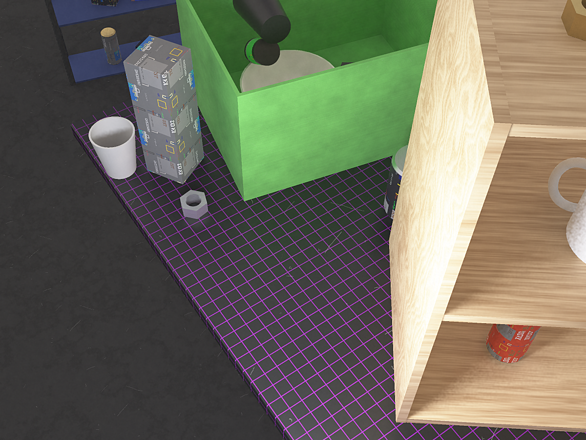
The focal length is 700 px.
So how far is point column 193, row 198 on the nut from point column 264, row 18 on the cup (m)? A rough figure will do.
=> 0.3
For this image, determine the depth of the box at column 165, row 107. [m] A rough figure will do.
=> 1.01
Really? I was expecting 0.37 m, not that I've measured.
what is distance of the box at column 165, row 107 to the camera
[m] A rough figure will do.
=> 1.01
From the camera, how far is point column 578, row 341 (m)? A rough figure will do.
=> 0.96
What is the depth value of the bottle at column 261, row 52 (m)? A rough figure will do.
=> 1.12
